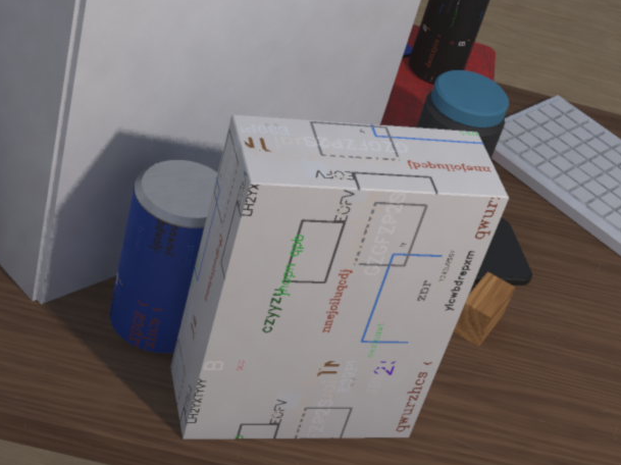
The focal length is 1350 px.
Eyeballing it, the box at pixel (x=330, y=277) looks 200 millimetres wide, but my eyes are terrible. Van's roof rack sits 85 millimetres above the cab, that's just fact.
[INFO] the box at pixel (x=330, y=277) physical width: 166 millimetres.
